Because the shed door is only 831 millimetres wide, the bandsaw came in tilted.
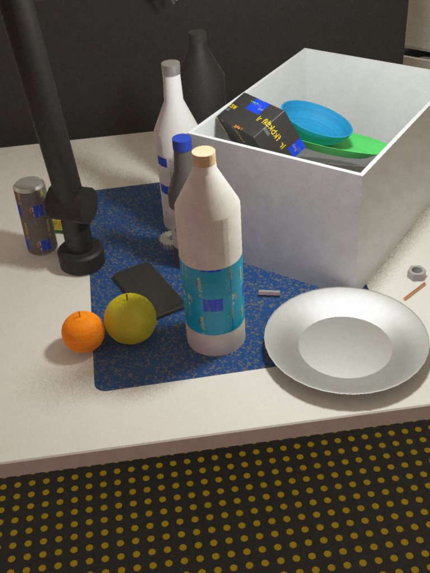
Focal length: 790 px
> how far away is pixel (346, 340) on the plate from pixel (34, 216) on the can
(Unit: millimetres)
563
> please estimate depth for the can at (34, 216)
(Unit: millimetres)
1337
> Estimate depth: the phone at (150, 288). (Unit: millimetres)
1284
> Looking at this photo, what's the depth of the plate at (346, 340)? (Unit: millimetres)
1164
